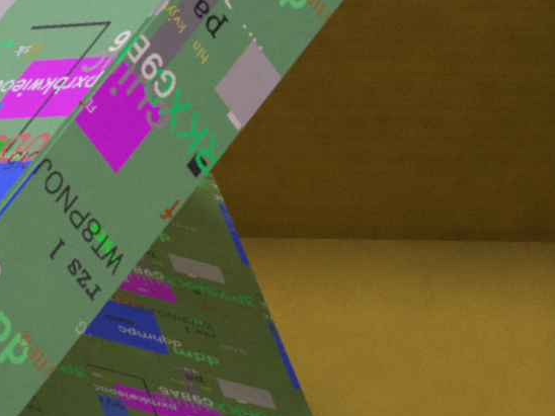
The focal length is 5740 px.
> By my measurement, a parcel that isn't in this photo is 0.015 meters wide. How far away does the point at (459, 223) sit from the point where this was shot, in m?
It's roughly 1.5 meters from the lens.
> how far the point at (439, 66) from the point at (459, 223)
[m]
I get 0.05 meters.
